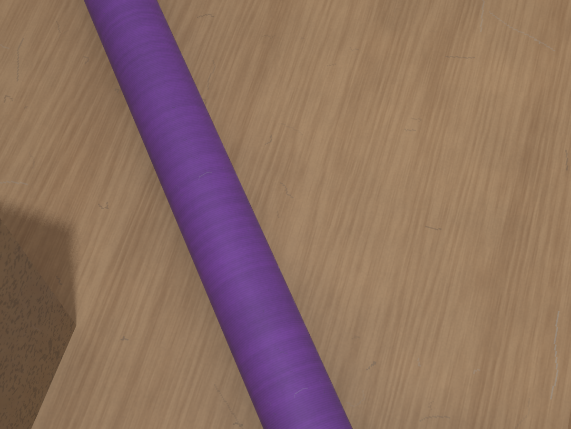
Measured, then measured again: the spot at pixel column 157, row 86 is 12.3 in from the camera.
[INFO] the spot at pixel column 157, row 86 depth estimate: 12.3 in
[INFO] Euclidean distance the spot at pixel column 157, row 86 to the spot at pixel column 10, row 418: 4.6 in
